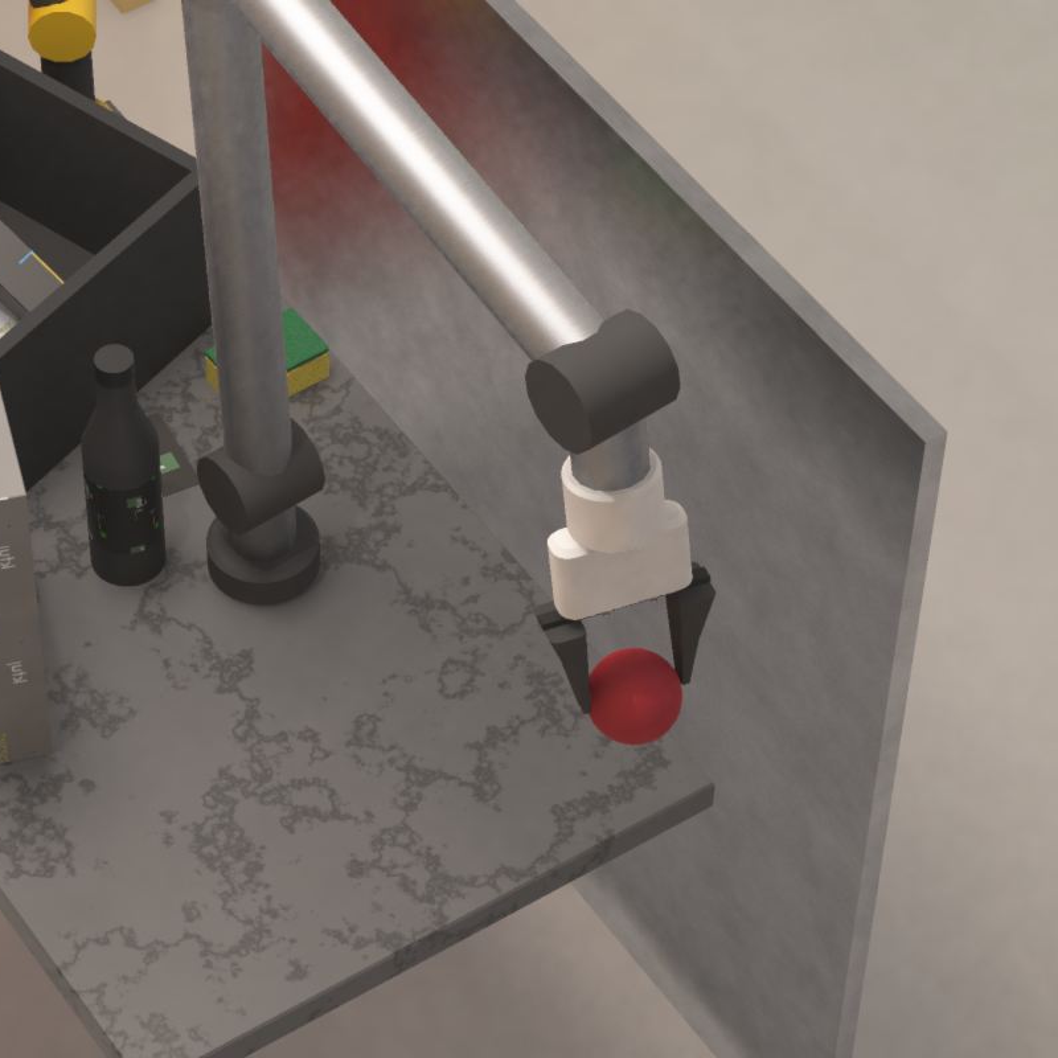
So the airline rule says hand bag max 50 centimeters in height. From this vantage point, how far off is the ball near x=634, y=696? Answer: 279 centimeters
